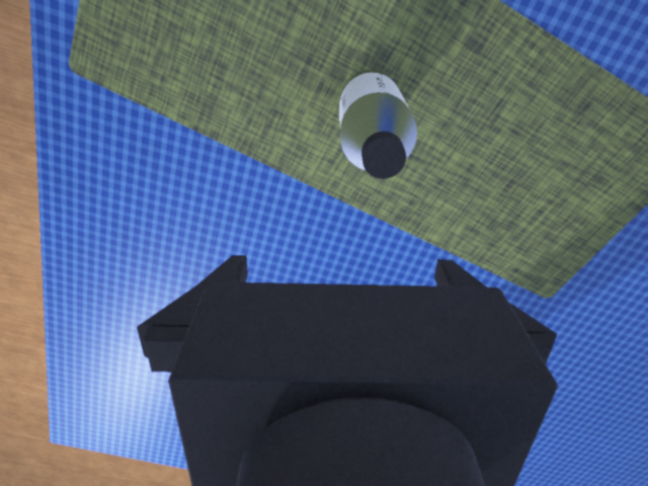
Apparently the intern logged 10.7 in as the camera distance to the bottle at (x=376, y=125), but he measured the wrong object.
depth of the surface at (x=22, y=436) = 81.6 in.
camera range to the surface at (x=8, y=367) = 71.3 in.
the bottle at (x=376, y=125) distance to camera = 12 in.
